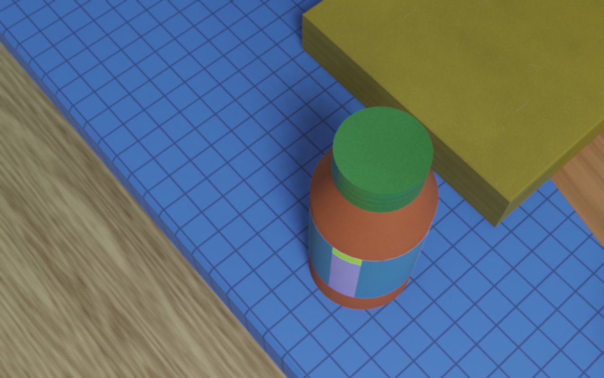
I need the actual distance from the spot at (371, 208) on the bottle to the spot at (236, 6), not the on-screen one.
That's roughly 17.6 cm.
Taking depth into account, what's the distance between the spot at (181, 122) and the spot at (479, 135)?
13.1 cm
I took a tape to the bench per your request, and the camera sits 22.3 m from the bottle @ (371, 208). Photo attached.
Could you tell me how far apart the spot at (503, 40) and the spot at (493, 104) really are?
Close to 3.4 cm.
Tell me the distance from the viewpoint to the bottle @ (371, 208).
It looks closer to 22.3 cm, so I'd double-check that 22.3 m.
